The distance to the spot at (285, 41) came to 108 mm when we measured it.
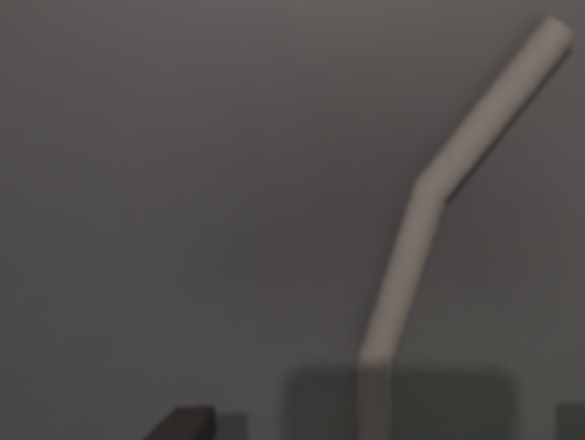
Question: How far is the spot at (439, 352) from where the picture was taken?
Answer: 122 mm

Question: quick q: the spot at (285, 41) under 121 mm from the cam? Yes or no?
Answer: yes

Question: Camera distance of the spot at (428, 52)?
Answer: 107 mm

